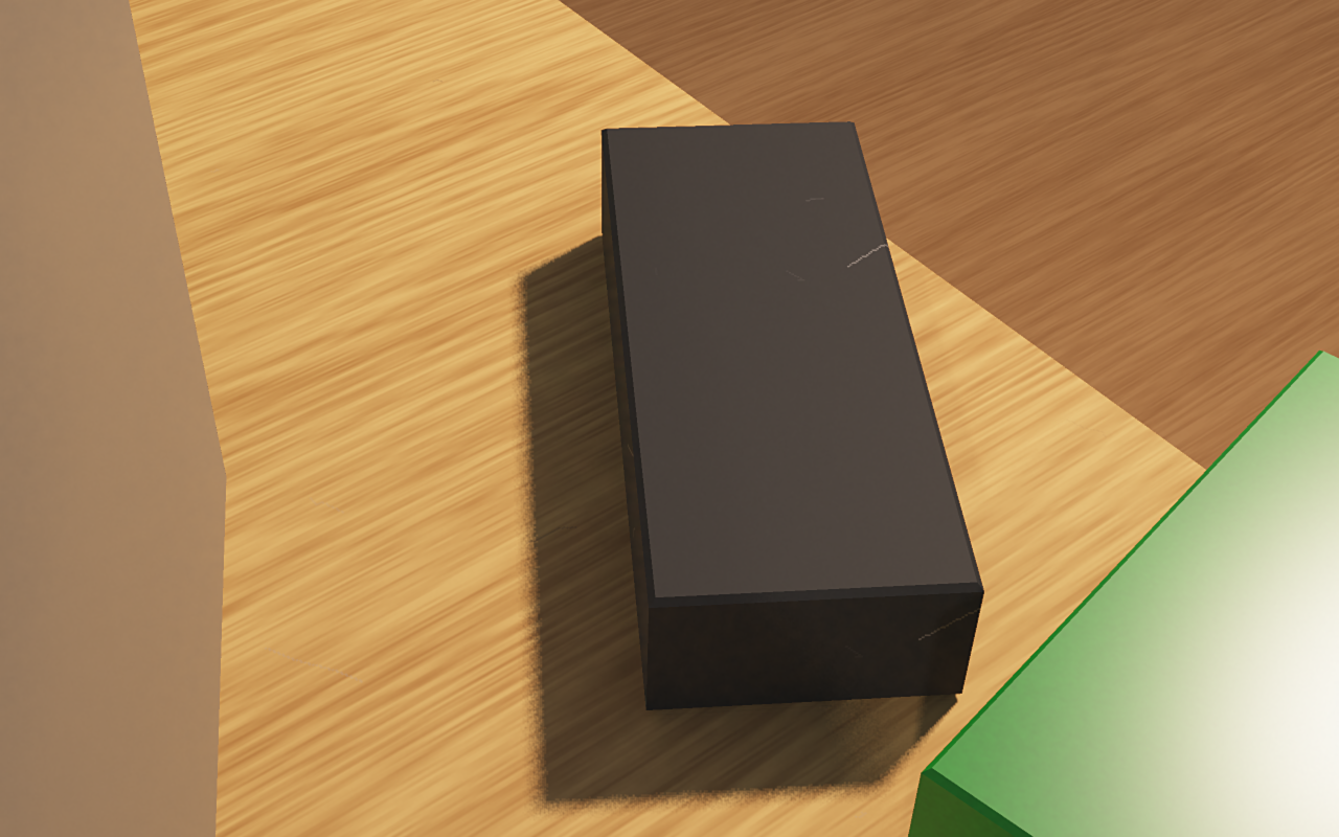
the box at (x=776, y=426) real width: 3.9 centimeters.
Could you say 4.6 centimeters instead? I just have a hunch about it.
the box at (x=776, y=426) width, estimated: 3.9 centimeters.
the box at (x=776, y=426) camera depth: 22.2 centimeters.
